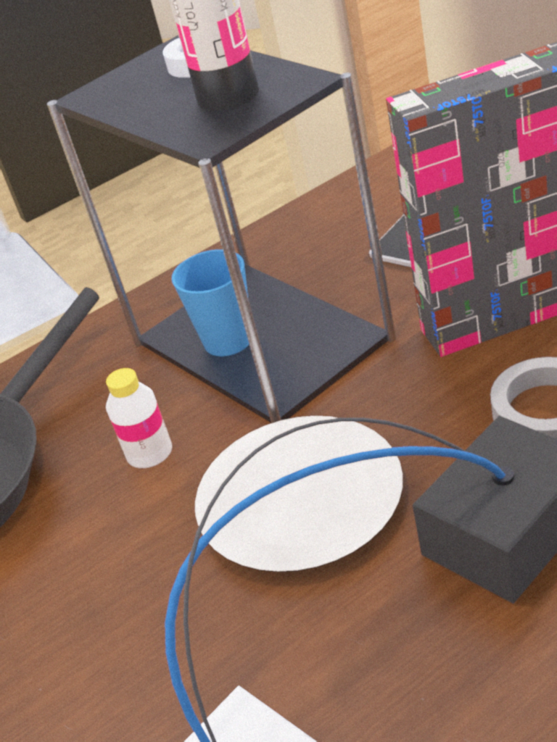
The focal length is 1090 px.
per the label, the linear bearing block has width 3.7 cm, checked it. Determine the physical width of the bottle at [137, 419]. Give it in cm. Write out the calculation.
Depth ~ 110.1 cm
Endpoints: (113, 426), (158, 409)
Apparent size = sqrt((158 - 113)**2 + (426 - 409)**2) = 48 px
Physical size = depth * apparent size / focal length = 110.1 * 48 / 1090 = 4.8 cm
